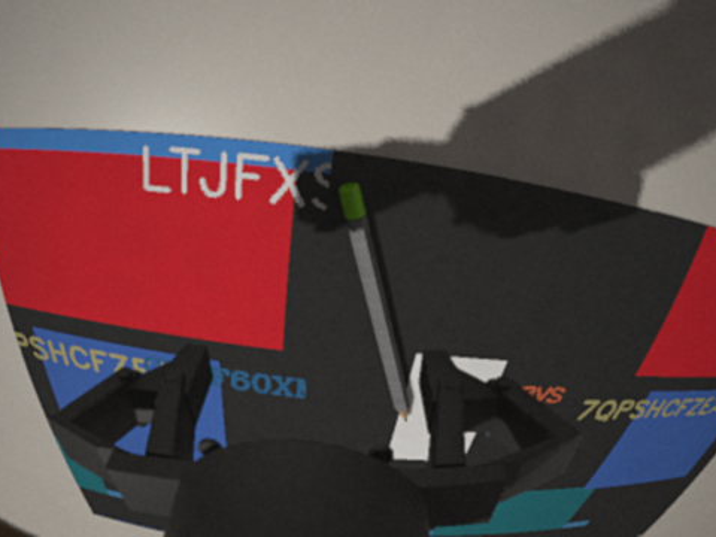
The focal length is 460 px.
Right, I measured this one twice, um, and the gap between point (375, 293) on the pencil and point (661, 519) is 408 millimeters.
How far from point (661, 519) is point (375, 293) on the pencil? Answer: 408 millimeters, going by the figure you gave.
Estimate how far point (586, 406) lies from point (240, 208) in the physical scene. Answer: Straight line: 222 millimeters.
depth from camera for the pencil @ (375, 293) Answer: The camera is 192 millimeters from the pencil @ (375, 293).
